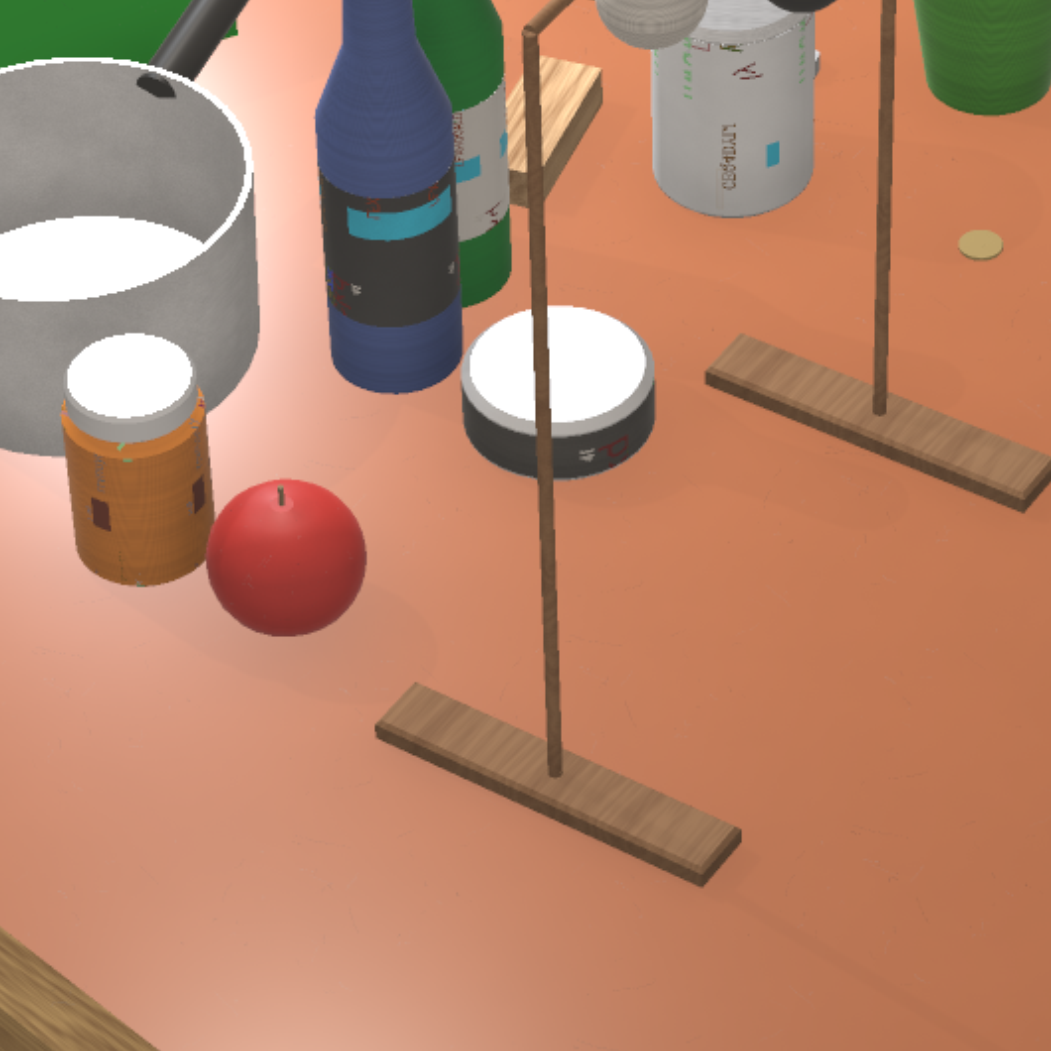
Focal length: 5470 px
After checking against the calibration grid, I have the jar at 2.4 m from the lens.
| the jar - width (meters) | 0.06 |
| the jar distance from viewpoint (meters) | 2.4 |
